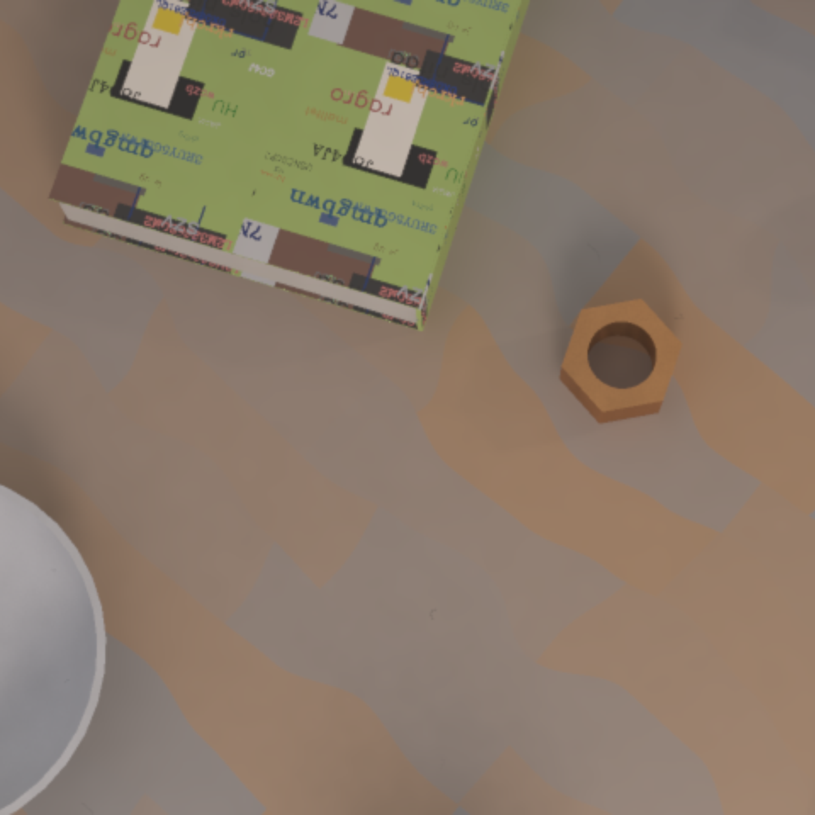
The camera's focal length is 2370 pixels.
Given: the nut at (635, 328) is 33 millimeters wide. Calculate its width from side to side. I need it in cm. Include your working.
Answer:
Real size = 3.3 cm (as stated)
No estimate is needed, so the answer is 3.3 cm.
